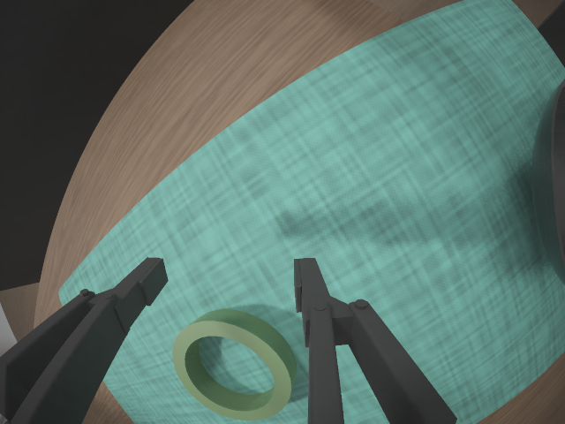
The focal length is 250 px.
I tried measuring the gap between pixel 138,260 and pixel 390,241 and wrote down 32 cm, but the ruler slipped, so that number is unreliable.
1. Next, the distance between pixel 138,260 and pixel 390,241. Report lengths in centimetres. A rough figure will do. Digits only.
21
